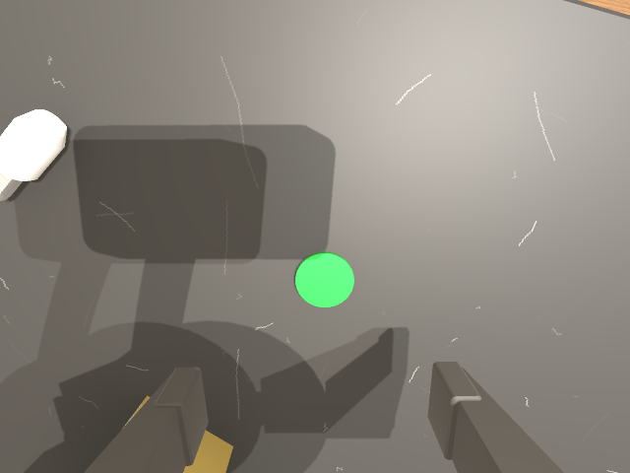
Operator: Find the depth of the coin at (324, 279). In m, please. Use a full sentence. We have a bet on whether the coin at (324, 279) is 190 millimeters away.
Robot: The camera sees the coin at (324, 279) at a depth of 0.117 meters.
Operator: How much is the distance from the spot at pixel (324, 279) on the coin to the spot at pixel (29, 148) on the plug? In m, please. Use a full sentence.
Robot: In the real scene, the spot at pixel (324, 279) on the coin and the spot at pixel (29, 148) on the plug are separated by 0.1 meters, point to point.
